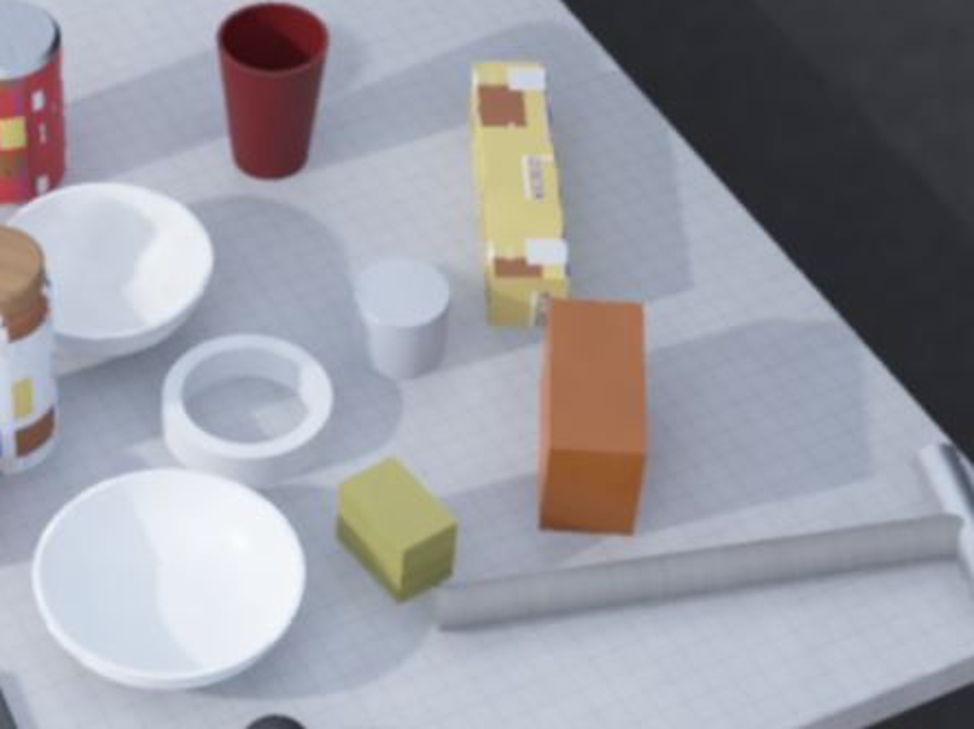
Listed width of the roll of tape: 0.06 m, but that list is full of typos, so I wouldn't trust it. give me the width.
Roughly 0.09 m
